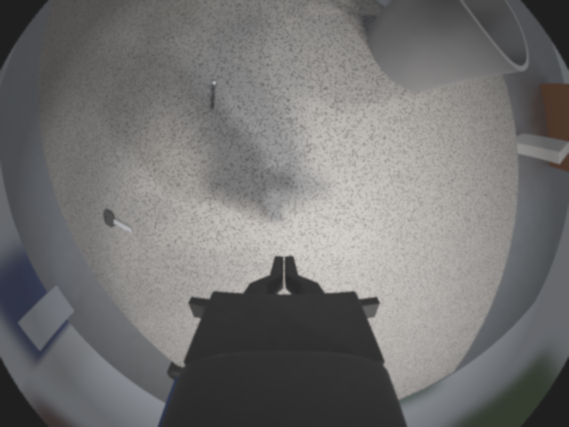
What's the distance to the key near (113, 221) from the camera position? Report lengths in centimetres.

17.5 cm.

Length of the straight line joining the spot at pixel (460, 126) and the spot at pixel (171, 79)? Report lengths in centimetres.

28.6 cm.

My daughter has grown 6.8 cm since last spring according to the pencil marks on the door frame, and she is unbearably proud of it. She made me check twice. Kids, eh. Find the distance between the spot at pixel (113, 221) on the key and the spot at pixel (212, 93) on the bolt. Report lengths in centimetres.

18.7 cm.

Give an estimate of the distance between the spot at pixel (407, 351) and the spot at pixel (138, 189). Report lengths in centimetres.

49 cm.

